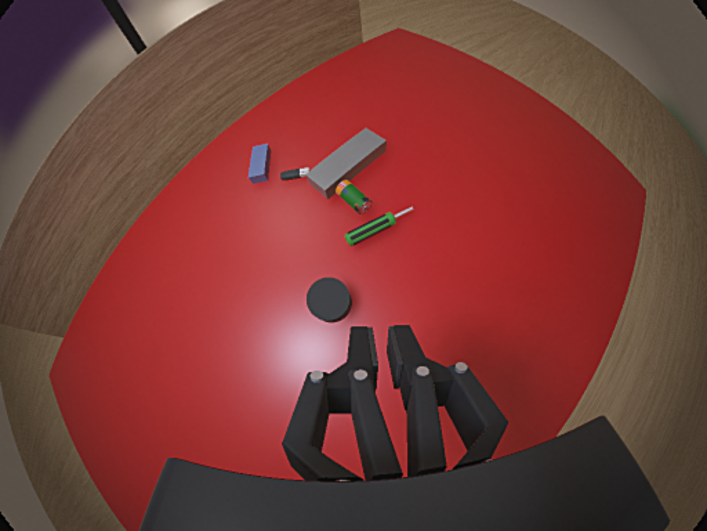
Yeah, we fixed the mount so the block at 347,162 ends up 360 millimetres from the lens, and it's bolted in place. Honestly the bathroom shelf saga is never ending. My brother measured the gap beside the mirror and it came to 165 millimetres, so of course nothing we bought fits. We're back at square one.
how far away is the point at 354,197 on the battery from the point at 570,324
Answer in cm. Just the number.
35.7

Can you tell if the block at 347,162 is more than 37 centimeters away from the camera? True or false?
false

